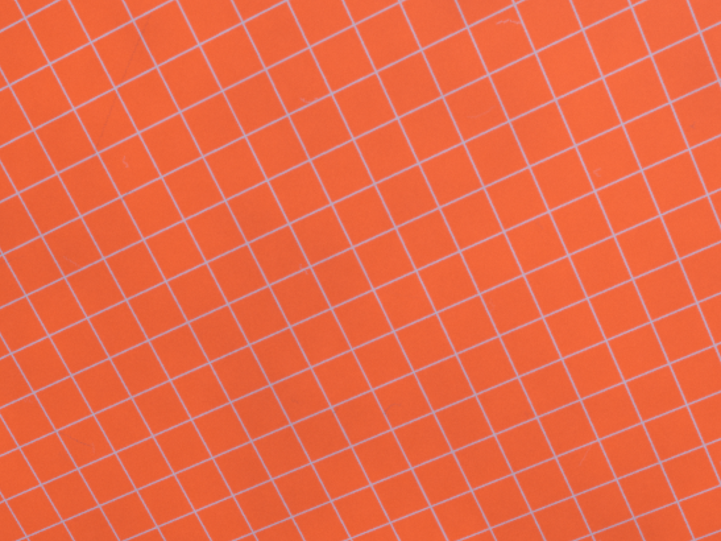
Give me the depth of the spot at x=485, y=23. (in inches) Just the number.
8.3
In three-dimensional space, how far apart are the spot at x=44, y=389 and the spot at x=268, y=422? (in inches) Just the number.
2.5
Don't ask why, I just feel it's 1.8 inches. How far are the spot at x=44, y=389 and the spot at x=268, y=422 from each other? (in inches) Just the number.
2.5
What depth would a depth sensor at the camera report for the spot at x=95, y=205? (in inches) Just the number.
9.2
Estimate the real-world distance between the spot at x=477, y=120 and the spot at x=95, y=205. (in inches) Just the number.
4.1
